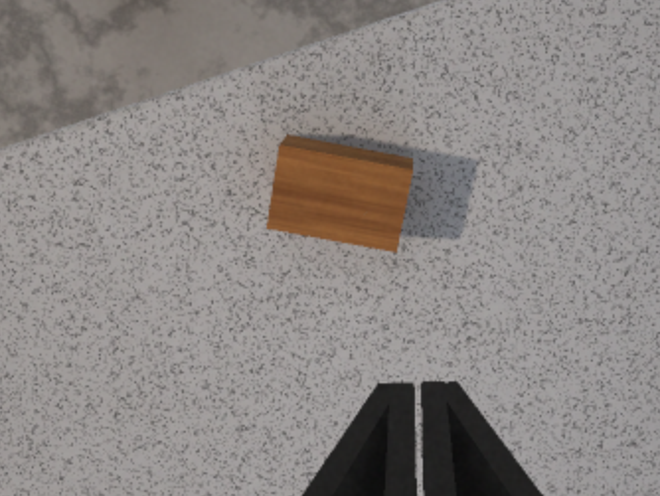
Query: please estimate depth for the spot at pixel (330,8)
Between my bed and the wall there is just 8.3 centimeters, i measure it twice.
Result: 92.4 centimeters.
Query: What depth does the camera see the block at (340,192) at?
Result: About 31.6 centimeters from the camera.
